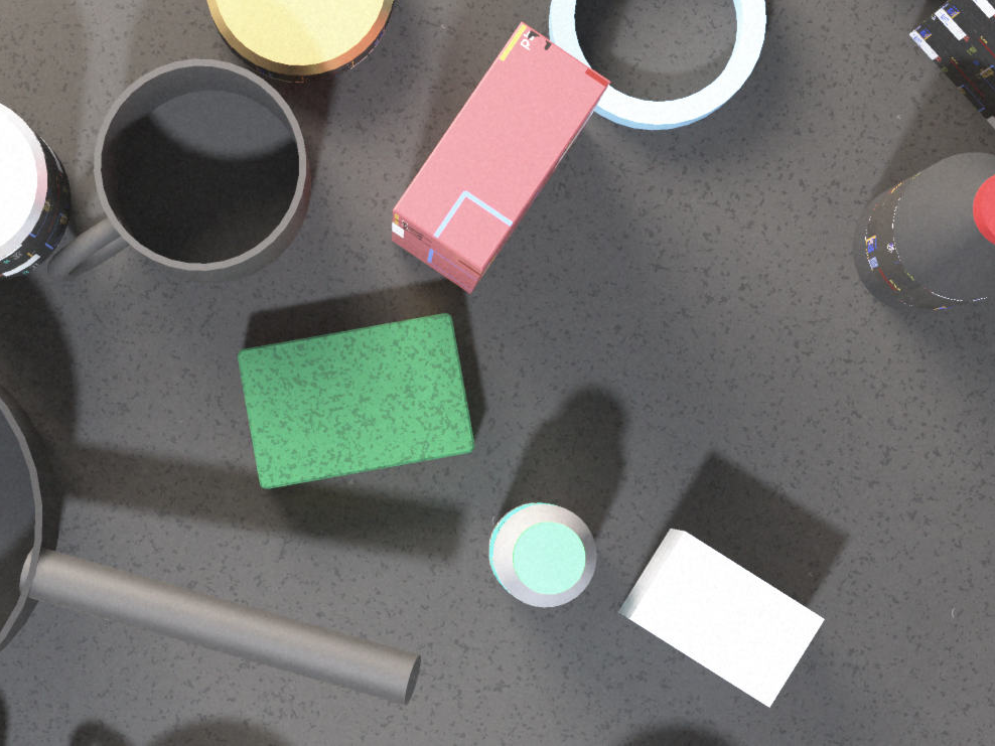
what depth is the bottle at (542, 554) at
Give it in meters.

~1.32 m.

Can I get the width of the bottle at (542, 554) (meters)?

~0.05 m.

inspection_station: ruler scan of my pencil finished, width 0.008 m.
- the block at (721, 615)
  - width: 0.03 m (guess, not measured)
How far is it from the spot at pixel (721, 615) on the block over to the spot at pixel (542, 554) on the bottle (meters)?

~0.09 m.

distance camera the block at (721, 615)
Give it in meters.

~1.36 m.

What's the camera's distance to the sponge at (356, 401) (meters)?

~1.4 m.

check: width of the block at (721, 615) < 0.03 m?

Nope.

